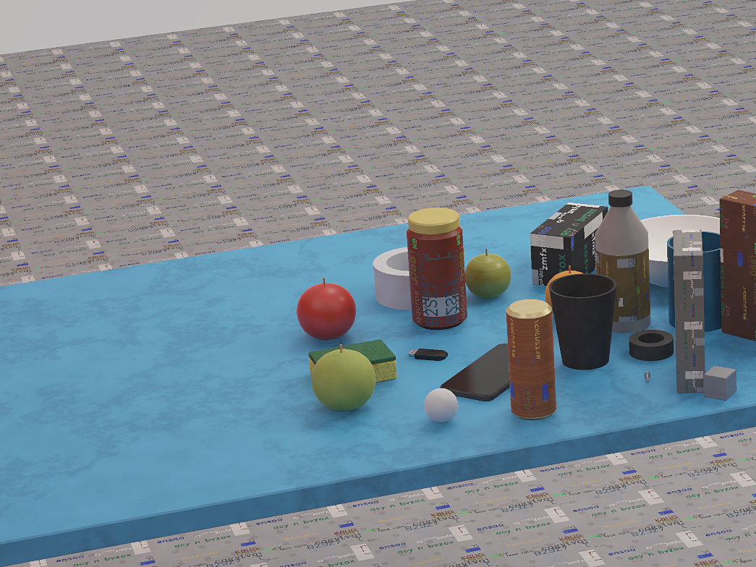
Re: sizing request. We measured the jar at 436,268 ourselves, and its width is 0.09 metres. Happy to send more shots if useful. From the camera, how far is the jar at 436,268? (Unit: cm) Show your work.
True size ≈ 9.0 cm (from the question)
Edge pixels: (409, 270), (464, 267)
Apparent size = sqrt((464 - 409)^2 + (270 - 267)^2) = 55 px
Focal length ≈ 2410 px
Depth = focal length * true size / apparent size = 2410 * 9.0 / 55 = 394.4 cm
